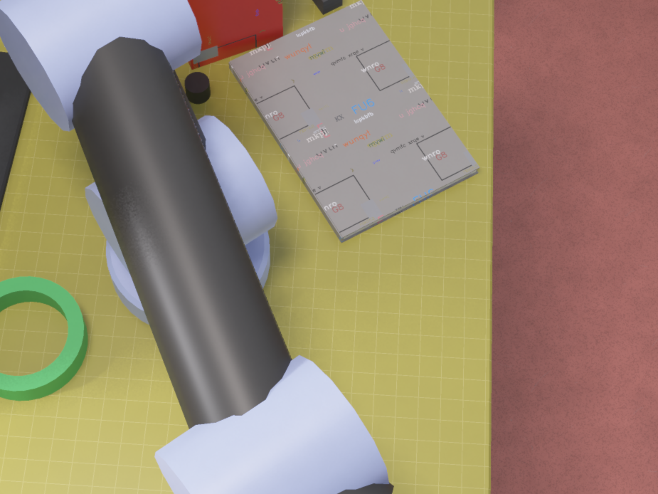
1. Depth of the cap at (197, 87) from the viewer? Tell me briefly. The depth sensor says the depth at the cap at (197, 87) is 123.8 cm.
The depth is 123.8 cm.
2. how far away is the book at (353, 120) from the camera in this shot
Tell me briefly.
The depth is 123.6 cm.
